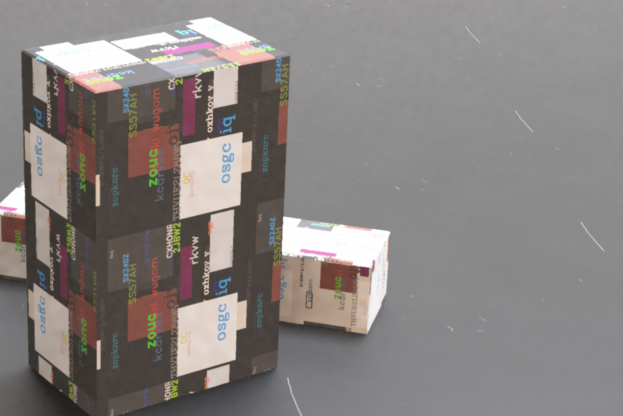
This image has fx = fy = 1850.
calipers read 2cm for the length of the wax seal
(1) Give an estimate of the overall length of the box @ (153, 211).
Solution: 17.4cm
